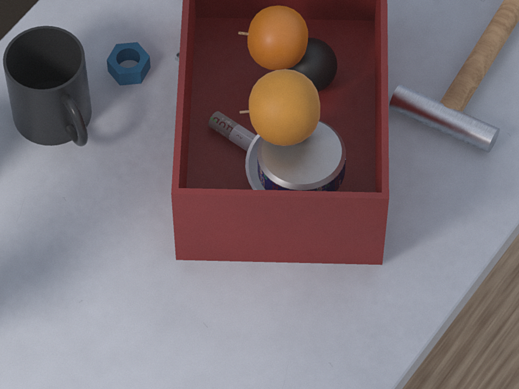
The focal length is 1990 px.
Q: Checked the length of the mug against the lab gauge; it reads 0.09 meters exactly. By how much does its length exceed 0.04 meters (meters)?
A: 0.05 meters
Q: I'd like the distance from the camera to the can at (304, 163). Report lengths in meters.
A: roughly 1.41 meters
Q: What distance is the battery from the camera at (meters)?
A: roughly 1.48 meters
